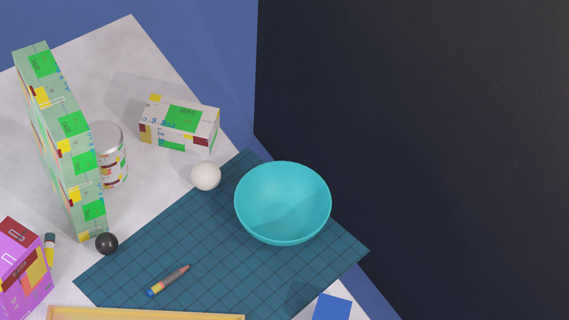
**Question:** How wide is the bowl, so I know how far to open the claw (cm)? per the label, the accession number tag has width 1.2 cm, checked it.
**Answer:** 15 cm.

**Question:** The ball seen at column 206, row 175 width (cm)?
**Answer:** 5 cm.

